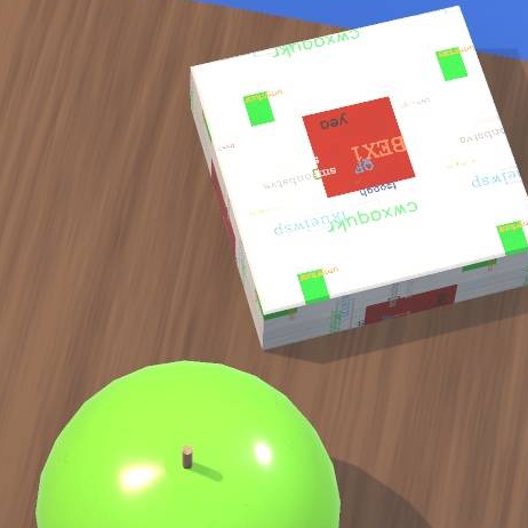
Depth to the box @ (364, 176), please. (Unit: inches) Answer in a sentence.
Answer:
The box @ (364, 176) has a depth from the camera of 28.7 inches.
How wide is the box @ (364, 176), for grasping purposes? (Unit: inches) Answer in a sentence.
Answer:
For the box @ (364, 176), the width is 3.3 inches.
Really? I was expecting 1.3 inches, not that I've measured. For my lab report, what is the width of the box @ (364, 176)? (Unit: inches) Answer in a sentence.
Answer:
Edge to edge, the box @ (364, 176) spans 3.3 inches.
